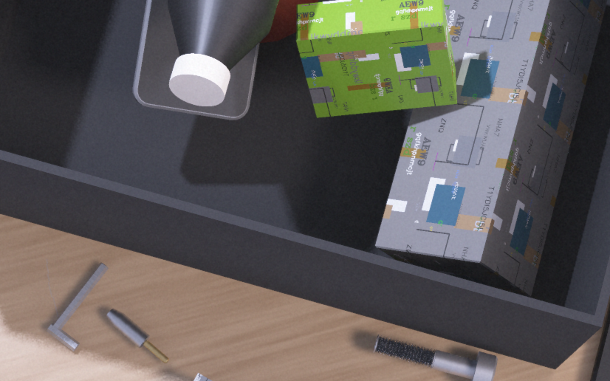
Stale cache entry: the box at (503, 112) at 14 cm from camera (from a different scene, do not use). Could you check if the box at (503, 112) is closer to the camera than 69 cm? No.
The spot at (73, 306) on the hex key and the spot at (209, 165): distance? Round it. My estimate is 12 cm.
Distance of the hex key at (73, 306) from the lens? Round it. Roughly 121 cm.
